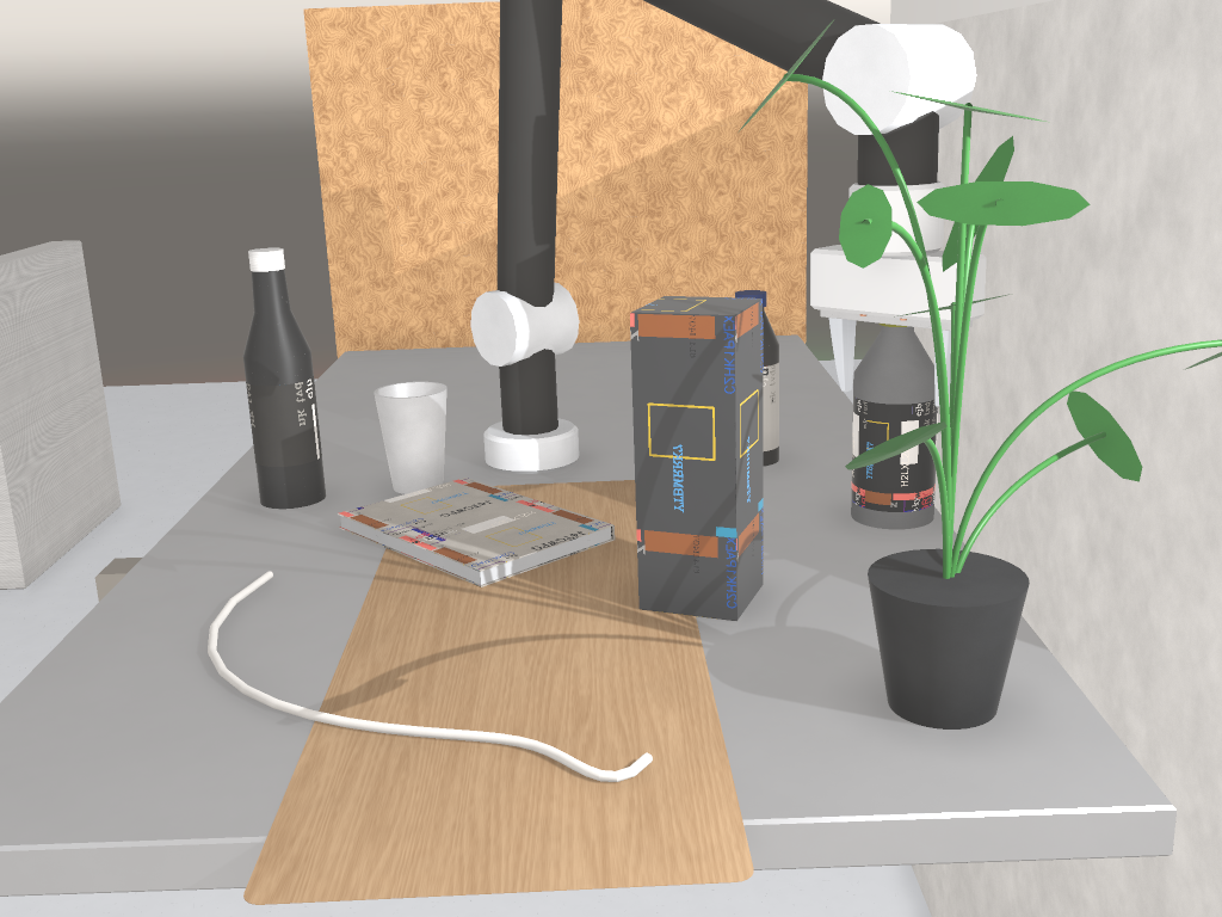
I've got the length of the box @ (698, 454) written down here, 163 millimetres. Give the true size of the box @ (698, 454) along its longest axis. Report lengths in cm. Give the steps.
Real size: about 16.3 cm, as given
So the length is 16.3 cm.
